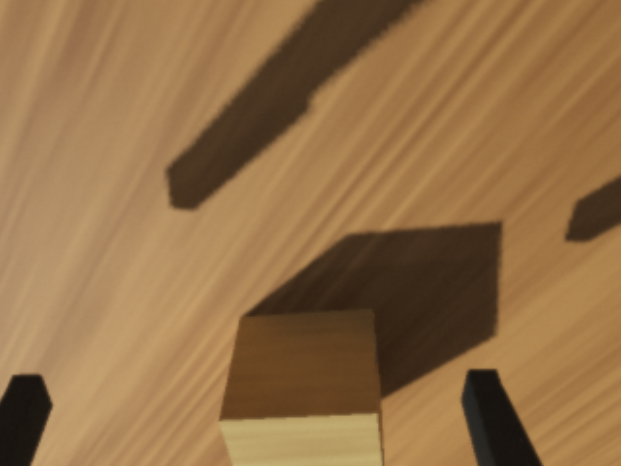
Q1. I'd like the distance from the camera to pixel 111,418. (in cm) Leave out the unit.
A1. 20.2

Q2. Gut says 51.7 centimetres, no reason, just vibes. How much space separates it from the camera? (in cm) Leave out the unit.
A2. 20.2

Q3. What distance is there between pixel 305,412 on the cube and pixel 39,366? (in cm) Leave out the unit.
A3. 9.2

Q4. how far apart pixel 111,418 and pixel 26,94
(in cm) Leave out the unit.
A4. 10.7

